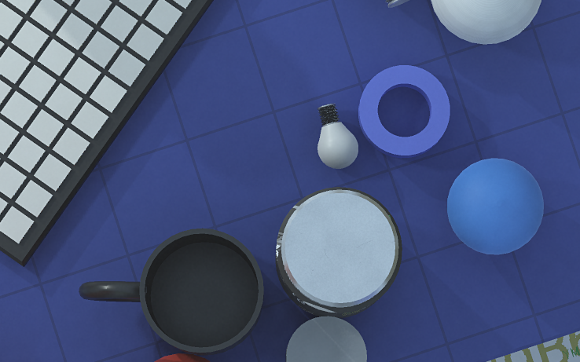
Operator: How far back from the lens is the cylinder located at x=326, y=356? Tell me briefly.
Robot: Around 1.69 m.
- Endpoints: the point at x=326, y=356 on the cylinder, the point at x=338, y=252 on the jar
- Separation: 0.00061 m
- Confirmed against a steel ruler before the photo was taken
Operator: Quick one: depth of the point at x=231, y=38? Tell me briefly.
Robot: Approximately 1.76 m.
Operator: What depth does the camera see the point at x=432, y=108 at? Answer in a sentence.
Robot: It's 1.74 m away.
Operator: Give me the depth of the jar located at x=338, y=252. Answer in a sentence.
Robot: I'd say 1.62 m.
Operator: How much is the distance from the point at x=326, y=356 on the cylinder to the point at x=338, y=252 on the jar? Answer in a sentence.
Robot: 0.00061 m can't be right. It looks like about 0.1 m.
